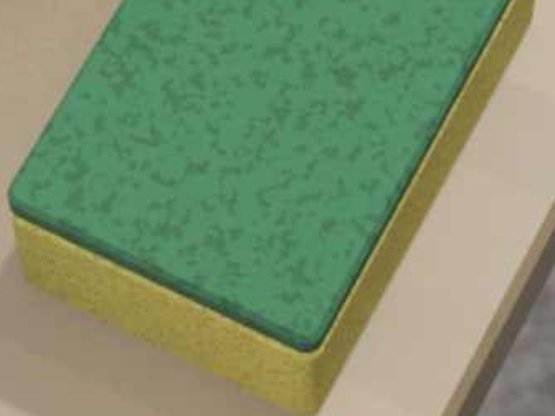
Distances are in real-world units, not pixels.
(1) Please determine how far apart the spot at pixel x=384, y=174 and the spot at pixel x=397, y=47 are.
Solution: 0.9 inches
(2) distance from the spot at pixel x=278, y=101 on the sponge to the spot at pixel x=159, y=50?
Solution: 0.9 inches
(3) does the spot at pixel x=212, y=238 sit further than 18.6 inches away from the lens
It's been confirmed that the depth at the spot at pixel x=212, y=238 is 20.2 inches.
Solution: Yes
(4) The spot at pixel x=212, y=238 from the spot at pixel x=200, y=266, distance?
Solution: 0.2 inches
